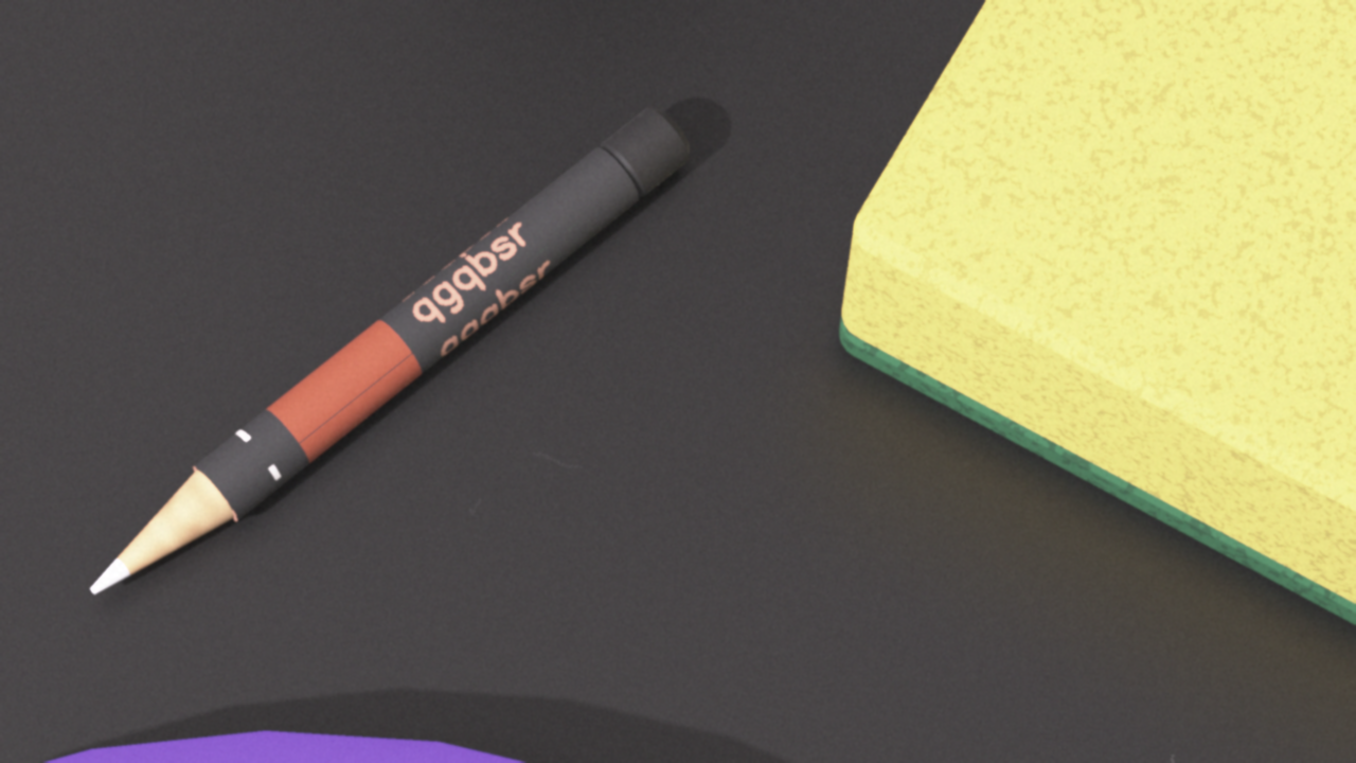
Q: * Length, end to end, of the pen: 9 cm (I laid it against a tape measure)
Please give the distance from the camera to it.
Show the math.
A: Physical size = 9.0 cm (given)
Edge pixels: (92, 591), (678, 126)
Size in the image = √((678 − 92)² + (591 − 126)²) = 748 px
Focal length ≈ 4370 px
Distance = focal length × physical size ÷ size in the image = 4370 × 9.0 ÷ 748 = 52.6 cm
